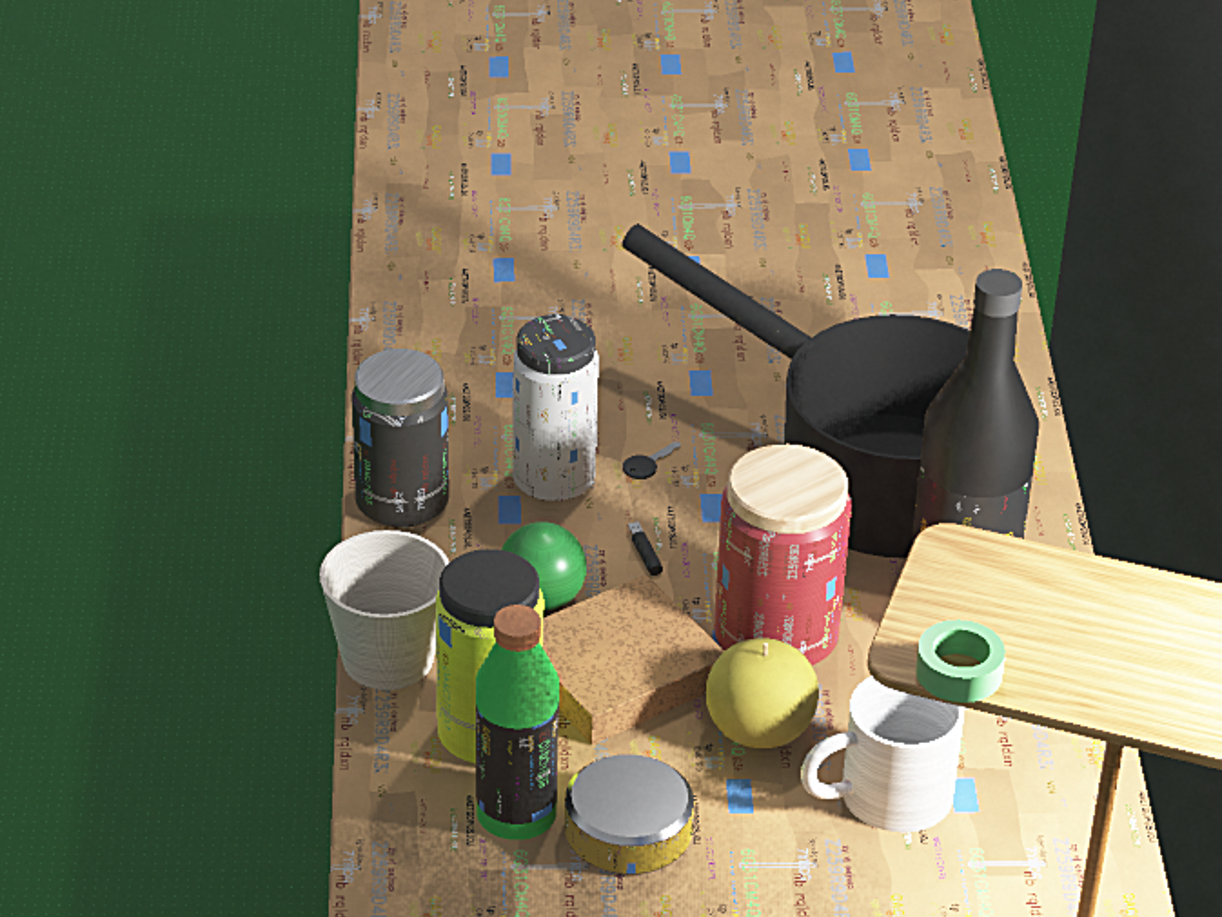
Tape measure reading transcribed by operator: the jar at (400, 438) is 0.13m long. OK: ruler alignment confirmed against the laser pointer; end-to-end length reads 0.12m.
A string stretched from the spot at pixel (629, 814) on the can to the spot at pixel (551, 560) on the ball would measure 0.23m.
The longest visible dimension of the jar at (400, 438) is 0.13m.
